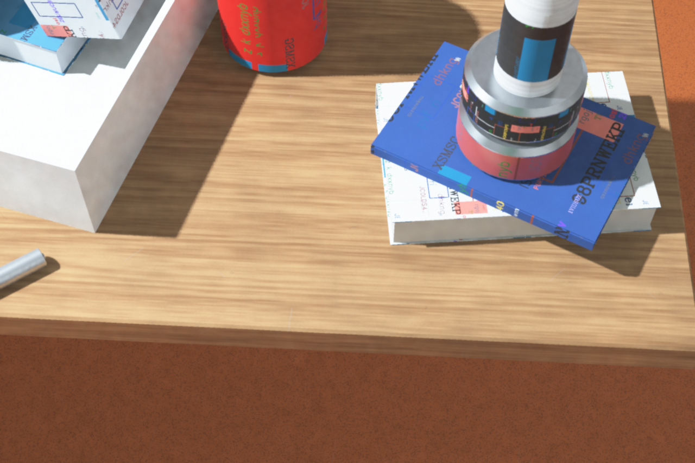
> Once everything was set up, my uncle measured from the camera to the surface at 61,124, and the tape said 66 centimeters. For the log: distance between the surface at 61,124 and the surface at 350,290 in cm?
20.6 centimeters
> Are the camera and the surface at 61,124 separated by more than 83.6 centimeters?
no
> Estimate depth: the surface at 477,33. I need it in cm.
70.6 centimeters.
